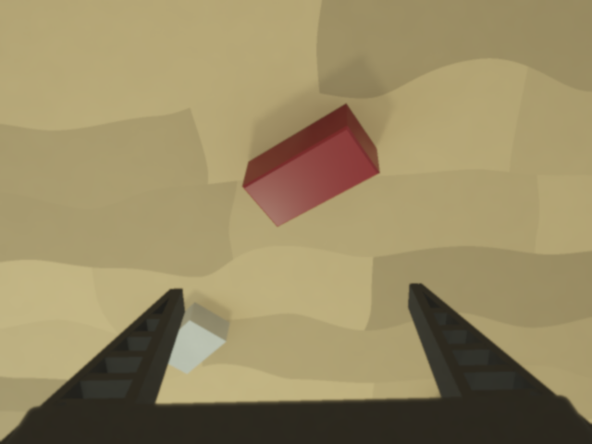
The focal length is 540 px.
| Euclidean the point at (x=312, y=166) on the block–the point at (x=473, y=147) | 0.08 m |
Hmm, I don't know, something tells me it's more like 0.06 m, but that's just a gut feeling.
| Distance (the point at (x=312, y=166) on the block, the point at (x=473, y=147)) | 0.08 m |
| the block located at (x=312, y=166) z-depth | 0.25 m |
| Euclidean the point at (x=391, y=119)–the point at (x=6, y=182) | 0.21 m |
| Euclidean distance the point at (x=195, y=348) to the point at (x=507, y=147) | 0.22 m |
